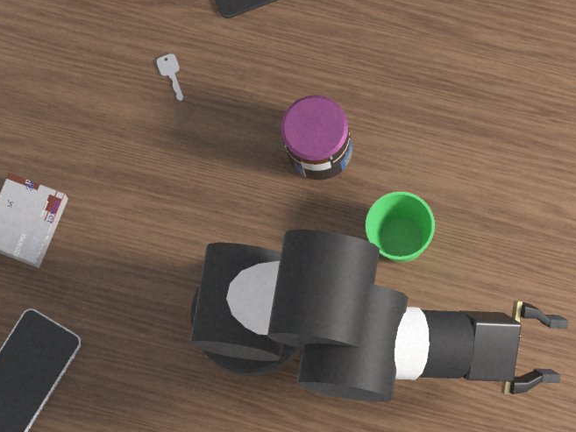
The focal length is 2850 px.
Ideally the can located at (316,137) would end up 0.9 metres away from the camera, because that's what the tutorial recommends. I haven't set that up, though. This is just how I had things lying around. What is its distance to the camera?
Somewhere near 3.1 metres.

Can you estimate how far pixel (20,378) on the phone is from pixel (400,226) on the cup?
The distance is about 0.5 metres.

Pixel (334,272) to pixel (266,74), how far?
My estimate is 0.4 metres.

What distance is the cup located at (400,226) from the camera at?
Close to 3.2 metres.

